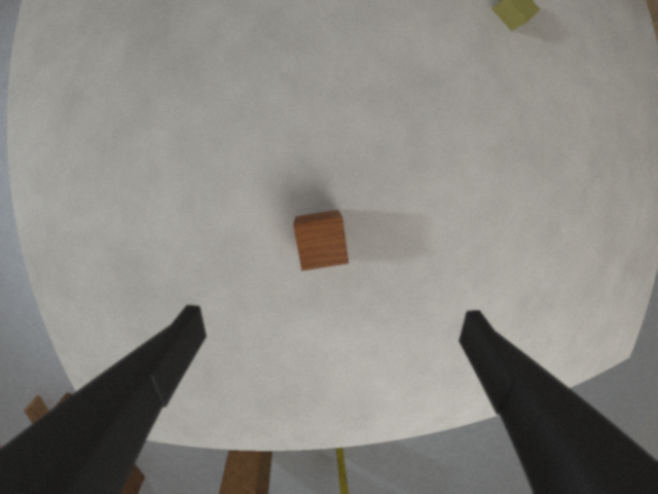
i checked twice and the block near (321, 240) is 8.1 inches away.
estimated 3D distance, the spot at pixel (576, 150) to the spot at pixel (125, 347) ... 20.1 inches
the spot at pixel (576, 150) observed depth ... 9 inches
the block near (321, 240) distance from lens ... 8.1 inches
